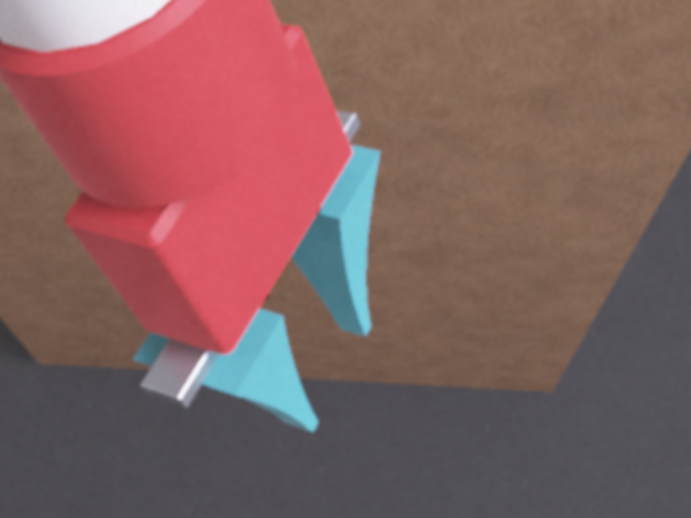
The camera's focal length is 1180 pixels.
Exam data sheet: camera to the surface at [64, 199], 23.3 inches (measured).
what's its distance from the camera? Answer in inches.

23.3 inches

